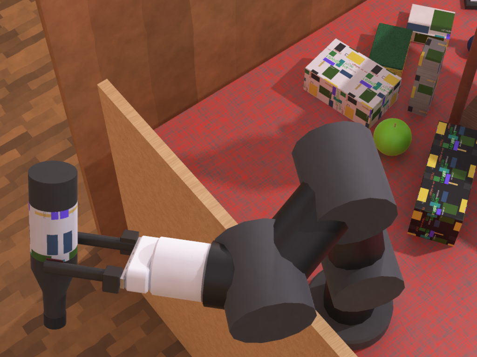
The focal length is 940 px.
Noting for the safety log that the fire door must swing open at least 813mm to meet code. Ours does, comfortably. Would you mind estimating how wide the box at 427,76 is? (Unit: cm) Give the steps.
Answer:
Distance from the camera ≈ 168.6 cm
Opposite edges: (416, 74), (437, 79)
Apparent size = √((437 - 416)² + (79 - 74)²) = 22 px
Actual size = distance from the camera × apparent size / focal length = 168.6 × 22 / 940 = 3.9 cm
